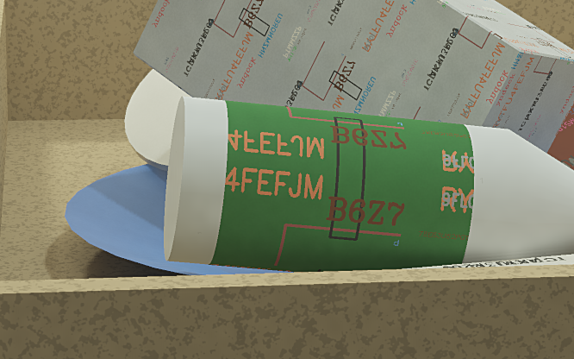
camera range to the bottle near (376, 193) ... 69 cm
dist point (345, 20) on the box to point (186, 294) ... 28 cm
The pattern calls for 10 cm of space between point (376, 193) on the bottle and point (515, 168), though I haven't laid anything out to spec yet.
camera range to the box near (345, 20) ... 80 cm
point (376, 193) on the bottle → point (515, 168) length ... 5 cm
